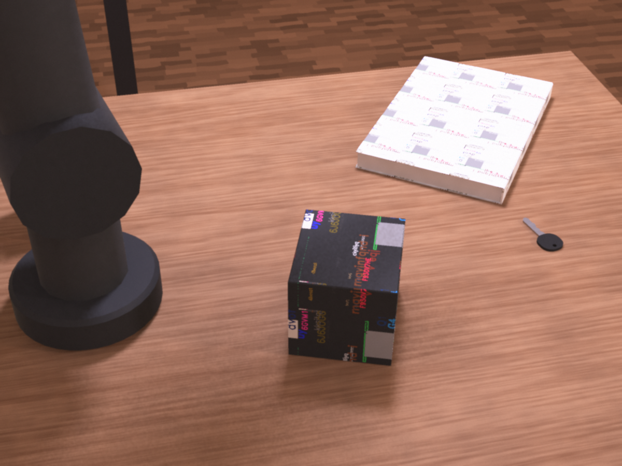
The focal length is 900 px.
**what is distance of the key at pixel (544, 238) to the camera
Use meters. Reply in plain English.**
I'd say 0.865 metres.

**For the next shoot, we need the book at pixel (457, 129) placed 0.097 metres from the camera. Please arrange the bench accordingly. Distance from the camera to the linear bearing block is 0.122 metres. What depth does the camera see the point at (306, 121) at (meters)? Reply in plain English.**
It's about 1.032 metres away.

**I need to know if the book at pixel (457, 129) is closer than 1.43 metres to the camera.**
yep

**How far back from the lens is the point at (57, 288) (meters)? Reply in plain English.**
Maybe 0.74 metres.

